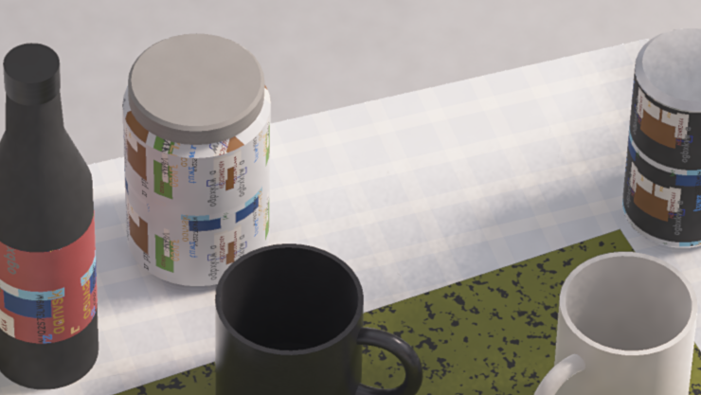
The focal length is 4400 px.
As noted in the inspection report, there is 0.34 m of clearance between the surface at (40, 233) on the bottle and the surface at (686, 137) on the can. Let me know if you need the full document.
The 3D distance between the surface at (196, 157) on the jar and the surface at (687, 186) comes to 0.26 m.
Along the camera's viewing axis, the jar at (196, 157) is 2.21 m out.
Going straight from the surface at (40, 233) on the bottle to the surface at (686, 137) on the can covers 0.34 m.
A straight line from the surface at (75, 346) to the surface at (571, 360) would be 0.26 m long.
